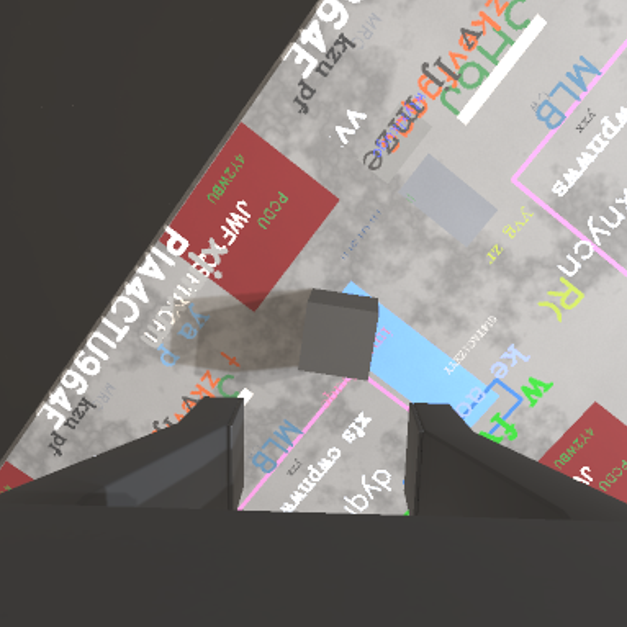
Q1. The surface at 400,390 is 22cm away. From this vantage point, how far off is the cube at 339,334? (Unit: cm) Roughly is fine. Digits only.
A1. 19

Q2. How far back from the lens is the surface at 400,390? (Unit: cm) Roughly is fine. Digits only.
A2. 22

